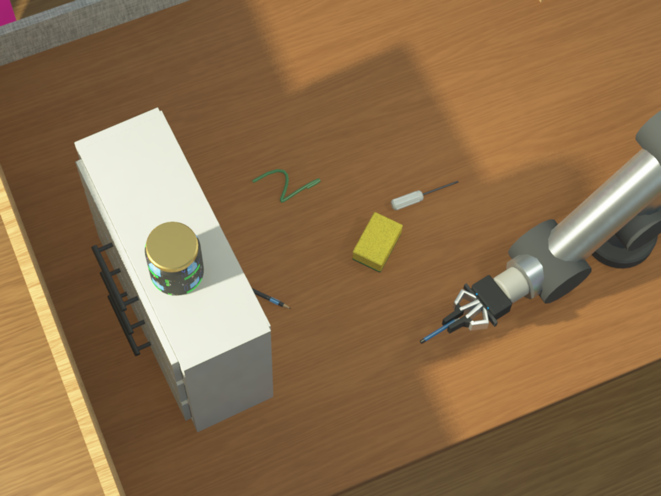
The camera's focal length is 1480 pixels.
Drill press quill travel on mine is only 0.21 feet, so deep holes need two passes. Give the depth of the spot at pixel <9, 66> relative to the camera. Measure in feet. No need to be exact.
Around 10 feet
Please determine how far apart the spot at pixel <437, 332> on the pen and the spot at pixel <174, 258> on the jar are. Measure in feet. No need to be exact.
Around 2 feet
